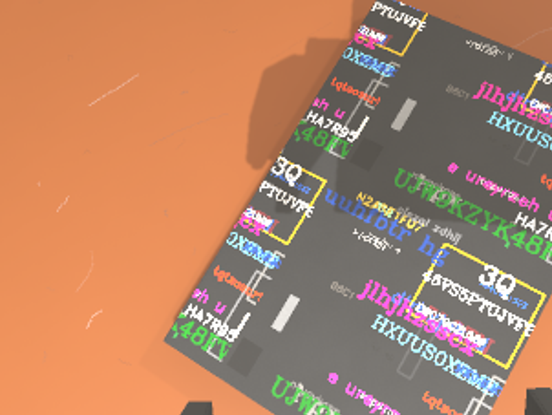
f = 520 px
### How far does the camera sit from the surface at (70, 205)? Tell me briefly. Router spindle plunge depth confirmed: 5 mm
242 mm from the camera.

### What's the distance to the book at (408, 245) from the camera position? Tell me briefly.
Roughly 193 mm from the viewpoint.

